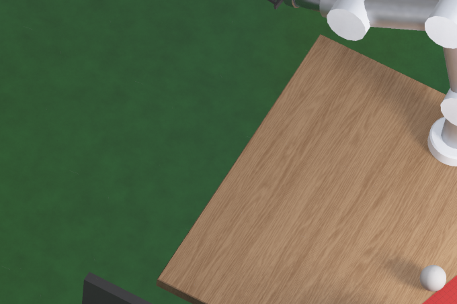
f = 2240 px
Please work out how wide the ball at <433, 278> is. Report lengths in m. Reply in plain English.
I'd put it at 0.06 m.
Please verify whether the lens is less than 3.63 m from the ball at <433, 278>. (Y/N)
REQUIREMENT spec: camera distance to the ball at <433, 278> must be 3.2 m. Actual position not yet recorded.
N.
